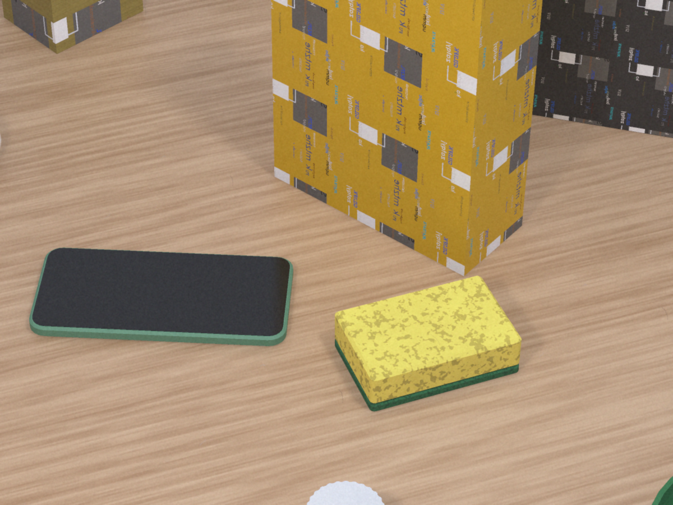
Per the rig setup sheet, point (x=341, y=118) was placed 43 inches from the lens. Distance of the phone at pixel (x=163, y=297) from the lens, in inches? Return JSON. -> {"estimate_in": 42}
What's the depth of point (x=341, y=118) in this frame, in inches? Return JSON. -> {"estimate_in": 43}
